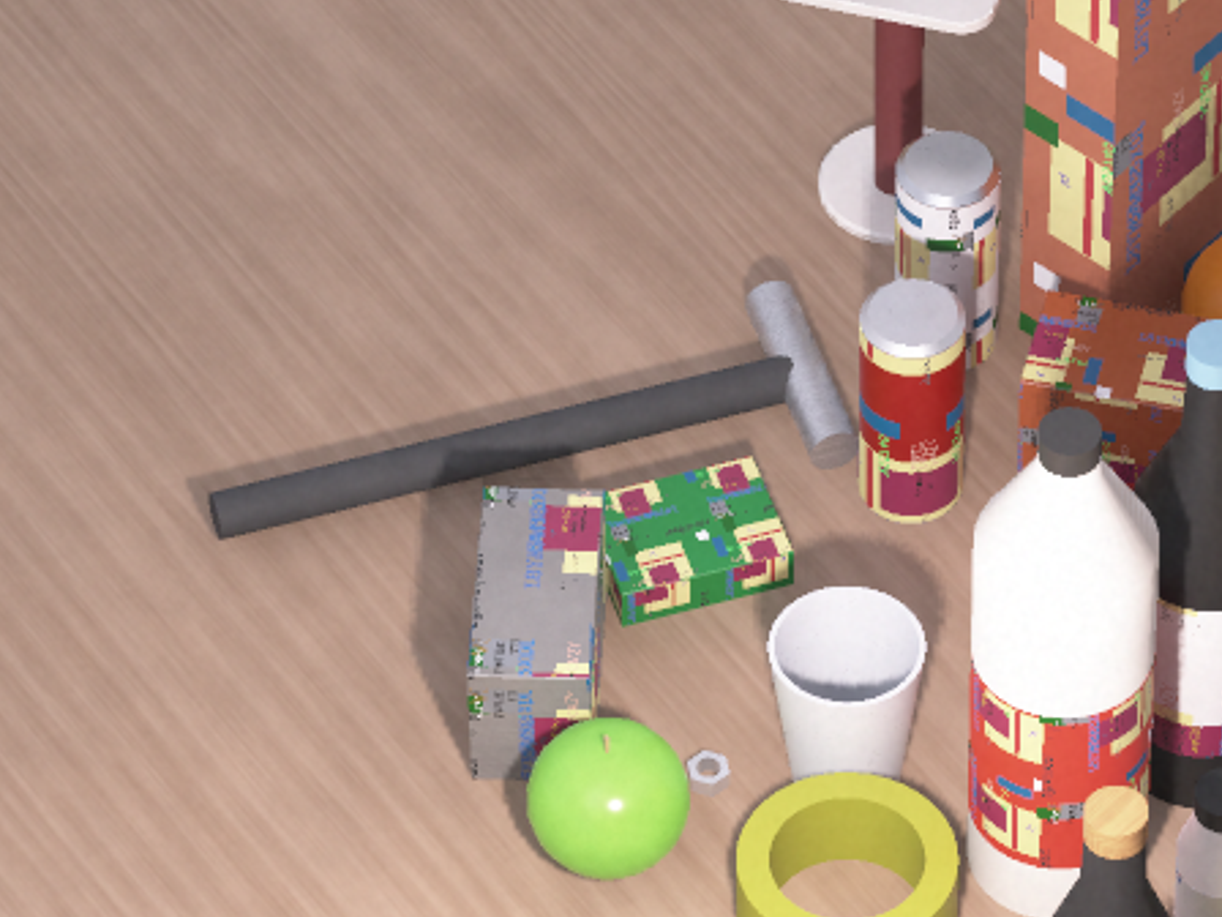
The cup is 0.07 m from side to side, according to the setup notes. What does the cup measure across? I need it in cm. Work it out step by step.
Real size: about 7.0 cm (given)
No estimate is needed, so the answer is 7.0 cm.
